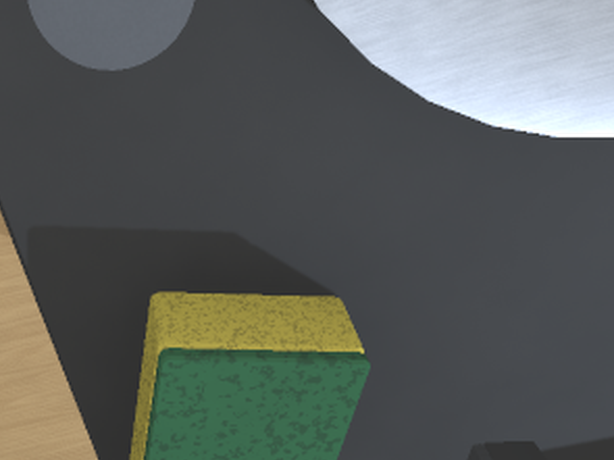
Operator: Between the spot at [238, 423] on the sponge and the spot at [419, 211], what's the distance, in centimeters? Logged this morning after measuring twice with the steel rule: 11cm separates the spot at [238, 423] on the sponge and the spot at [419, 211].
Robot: 11 centimetres.
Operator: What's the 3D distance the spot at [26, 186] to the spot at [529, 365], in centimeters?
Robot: 24.6 centimetres.
